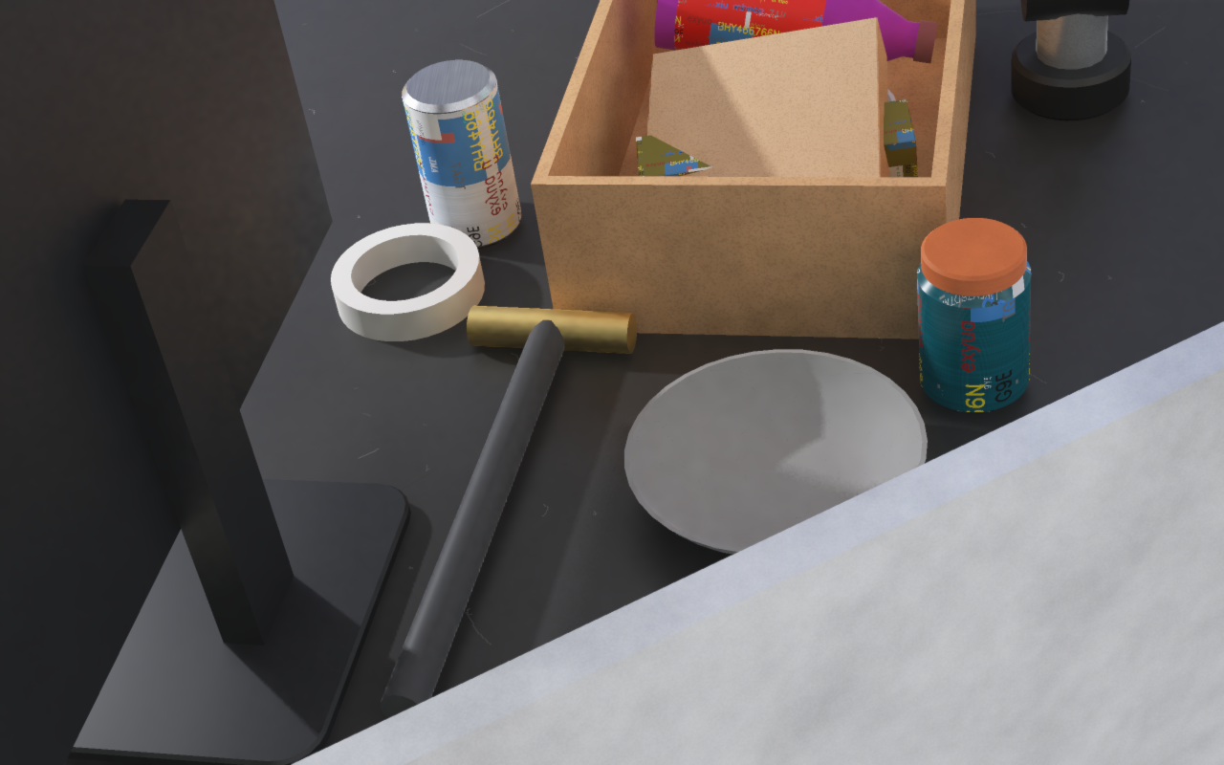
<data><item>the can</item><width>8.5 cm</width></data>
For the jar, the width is 8.6 cm.
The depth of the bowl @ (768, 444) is 156.1 cm.
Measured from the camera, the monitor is 129.5 cm away.
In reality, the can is 8.5 cm wide.
